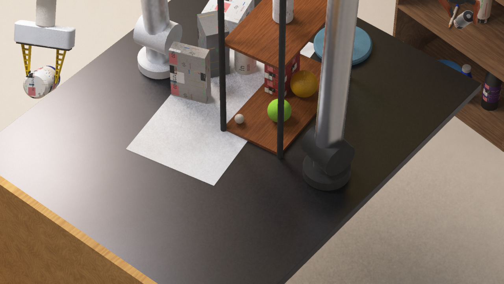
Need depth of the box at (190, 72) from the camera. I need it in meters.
3.86m

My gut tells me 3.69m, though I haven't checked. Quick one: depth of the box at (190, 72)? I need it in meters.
3.86m

